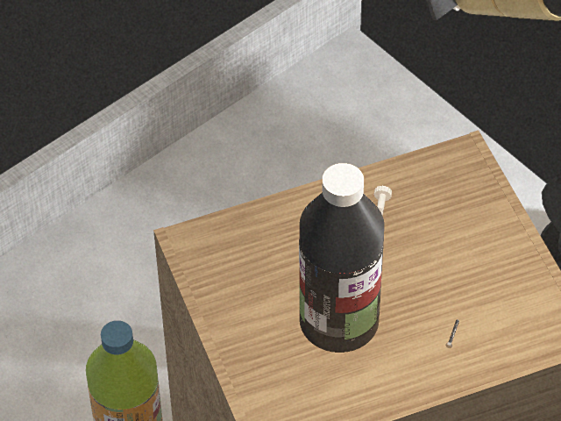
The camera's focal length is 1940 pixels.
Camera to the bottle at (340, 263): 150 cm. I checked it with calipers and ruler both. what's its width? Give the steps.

Depth ≈ 150.0 cm, as given
Opposite edges: (299, 257), (382, 257)
Size in pixels = 382 - 299 = 83 px
Actual size = depth · size in pixels / focal length = 150.0 · 83 / 1940 = 6.4 cm
